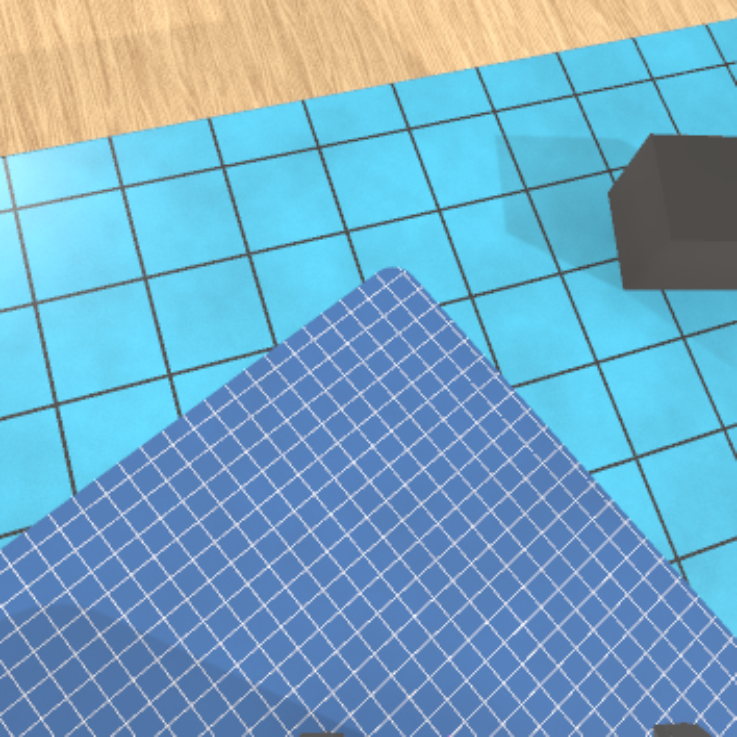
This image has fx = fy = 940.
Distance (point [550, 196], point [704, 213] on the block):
0.078 metres
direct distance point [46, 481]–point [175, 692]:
0.09 metres
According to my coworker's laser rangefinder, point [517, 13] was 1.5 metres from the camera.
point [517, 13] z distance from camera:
1.5 metres
